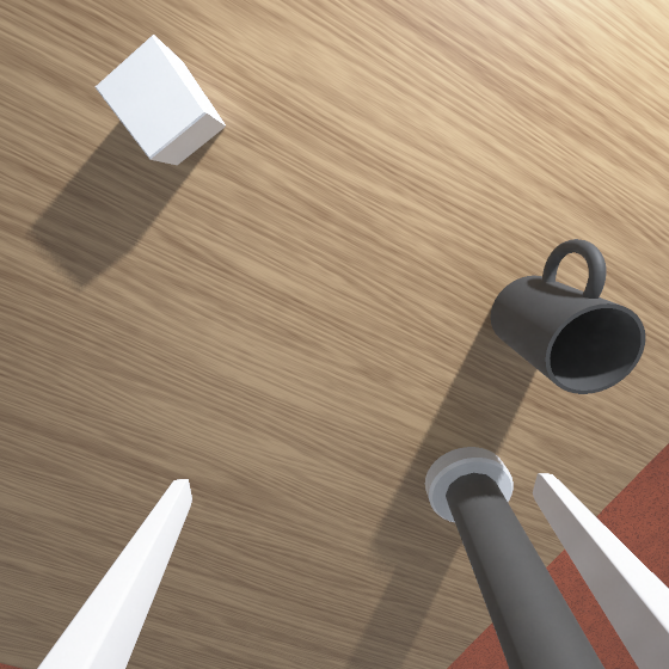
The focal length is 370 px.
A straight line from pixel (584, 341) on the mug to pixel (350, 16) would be 30.7 cm long.
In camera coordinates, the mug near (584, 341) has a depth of 30.5 cm.
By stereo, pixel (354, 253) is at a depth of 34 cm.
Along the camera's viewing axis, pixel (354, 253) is 34 cm out.
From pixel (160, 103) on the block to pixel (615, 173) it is 37 cm.
